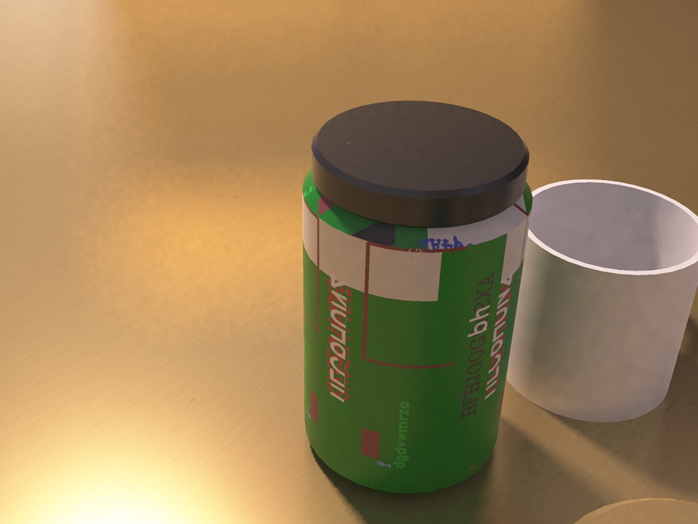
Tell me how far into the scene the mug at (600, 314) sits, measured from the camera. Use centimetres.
38.4 cm

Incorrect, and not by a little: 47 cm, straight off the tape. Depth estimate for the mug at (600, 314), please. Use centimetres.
47 cm

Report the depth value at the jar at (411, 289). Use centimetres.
38.3 cm

